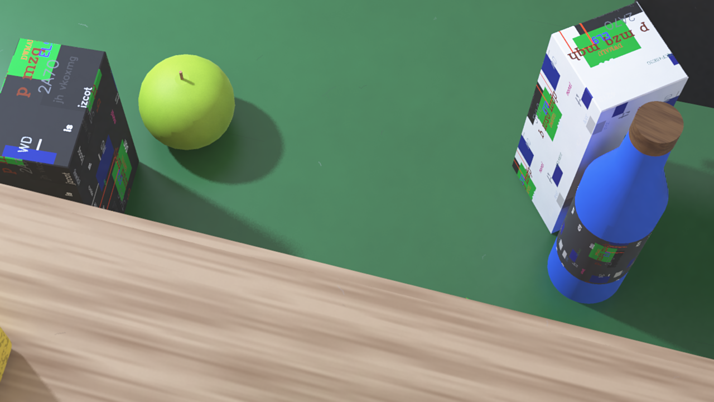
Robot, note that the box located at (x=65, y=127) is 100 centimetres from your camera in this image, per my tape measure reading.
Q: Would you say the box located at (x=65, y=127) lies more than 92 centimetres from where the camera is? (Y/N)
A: Y
